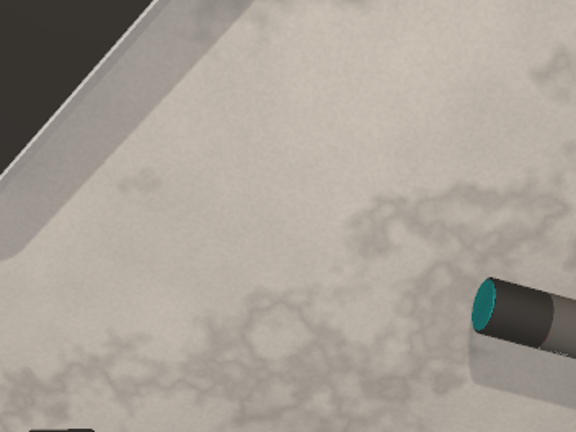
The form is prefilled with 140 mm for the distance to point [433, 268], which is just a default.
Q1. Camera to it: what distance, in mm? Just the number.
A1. 149

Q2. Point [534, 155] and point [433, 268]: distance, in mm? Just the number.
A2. 28

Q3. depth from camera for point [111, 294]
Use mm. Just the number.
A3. 153

